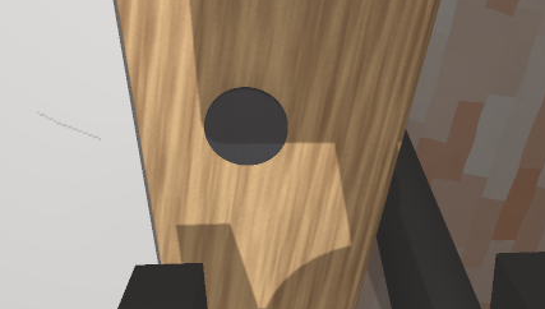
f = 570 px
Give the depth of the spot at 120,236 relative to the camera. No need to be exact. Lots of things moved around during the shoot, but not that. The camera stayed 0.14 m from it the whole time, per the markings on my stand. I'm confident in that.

0.14 m

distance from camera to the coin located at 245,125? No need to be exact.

0.13 m

